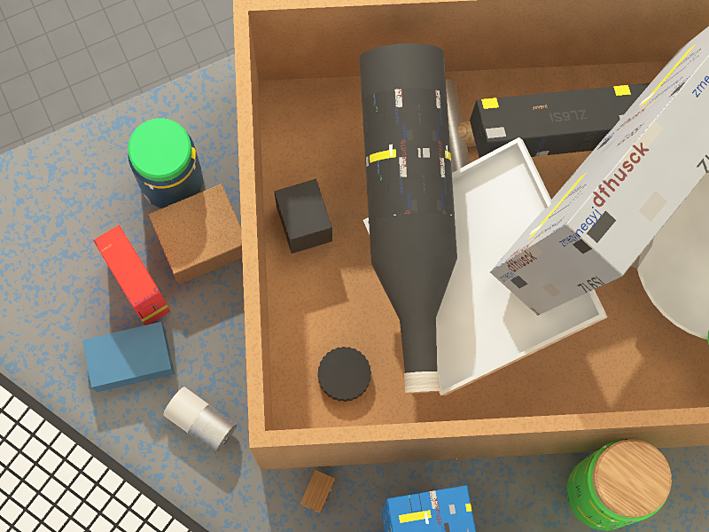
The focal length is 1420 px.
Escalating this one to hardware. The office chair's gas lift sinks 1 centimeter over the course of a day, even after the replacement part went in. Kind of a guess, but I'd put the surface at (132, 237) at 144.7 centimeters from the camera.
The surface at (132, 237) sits 138.3 centimeters from the camera.
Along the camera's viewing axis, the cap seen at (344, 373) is 133.5 centimeters out.
